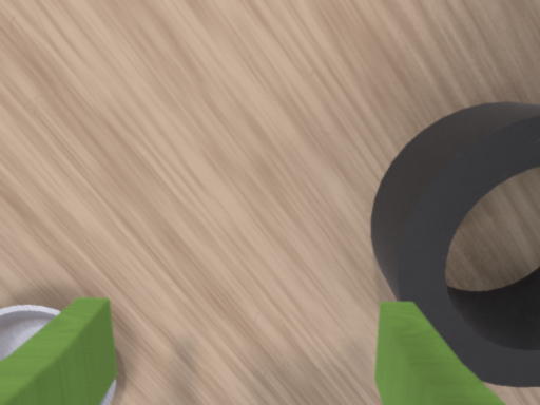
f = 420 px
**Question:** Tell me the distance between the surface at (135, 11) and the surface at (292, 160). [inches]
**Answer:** 3.7

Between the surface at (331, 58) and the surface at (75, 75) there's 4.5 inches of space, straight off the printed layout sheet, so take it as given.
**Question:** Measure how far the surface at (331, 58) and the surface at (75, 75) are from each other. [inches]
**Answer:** 4.5

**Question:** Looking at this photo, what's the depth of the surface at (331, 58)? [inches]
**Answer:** 7.2

